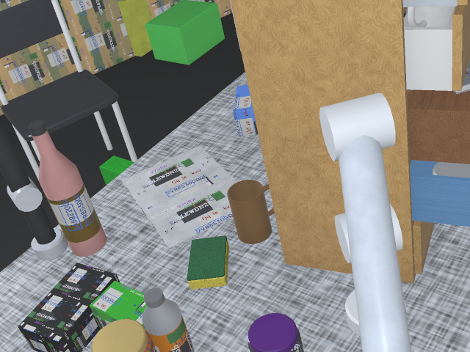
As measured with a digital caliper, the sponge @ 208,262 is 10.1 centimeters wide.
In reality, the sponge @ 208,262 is 10.1 centimeters wide.
